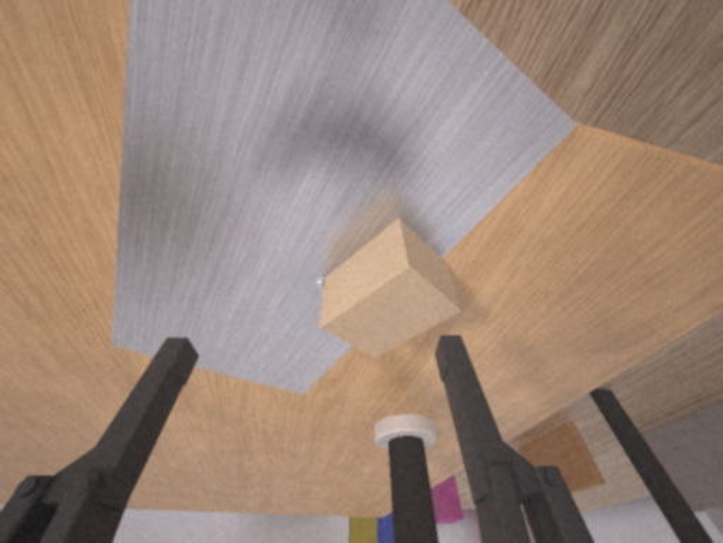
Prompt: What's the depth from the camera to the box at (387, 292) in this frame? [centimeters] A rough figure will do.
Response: 17 cm.

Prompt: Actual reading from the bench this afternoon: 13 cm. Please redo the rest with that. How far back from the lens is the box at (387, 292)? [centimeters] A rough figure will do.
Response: 13 cm.

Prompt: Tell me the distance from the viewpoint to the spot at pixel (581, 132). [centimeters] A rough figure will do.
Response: 12 cm.

